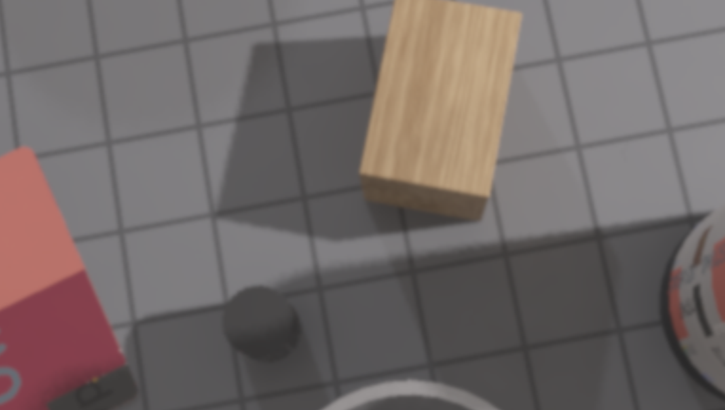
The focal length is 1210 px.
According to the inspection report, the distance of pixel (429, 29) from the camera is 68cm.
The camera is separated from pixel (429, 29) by 68cm.
